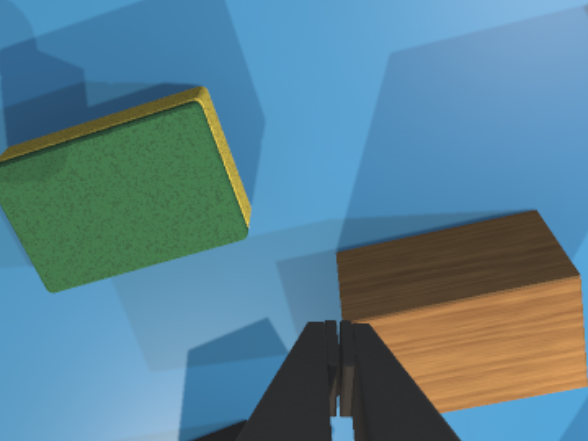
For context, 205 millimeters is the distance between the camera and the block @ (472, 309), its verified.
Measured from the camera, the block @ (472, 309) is 205 millimeters away.
